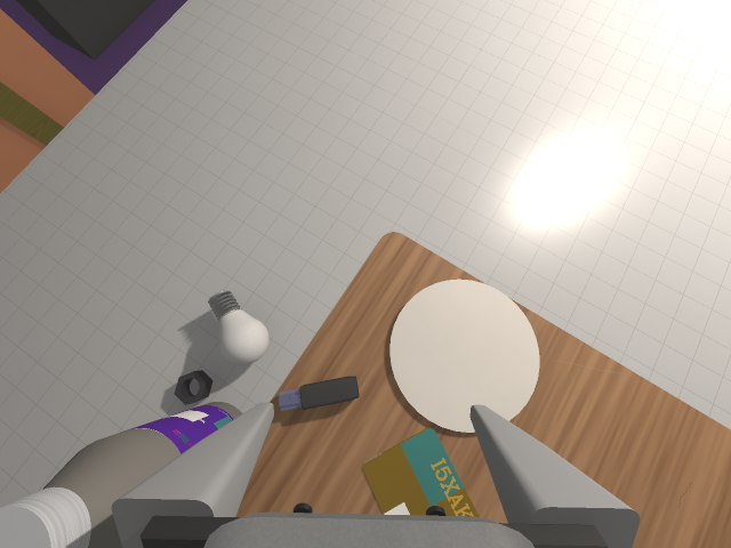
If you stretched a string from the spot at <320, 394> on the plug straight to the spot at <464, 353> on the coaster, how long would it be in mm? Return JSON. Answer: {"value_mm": 103}
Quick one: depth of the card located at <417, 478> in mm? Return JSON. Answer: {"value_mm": 202}
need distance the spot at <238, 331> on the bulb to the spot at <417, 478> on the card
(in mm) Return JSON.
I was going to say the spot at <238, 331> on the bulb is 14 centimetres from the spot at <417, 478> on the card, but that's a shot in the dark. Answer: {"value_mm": 151}
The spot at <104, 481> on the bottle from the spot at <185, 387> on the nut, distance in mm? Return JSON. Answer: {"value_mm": 106}
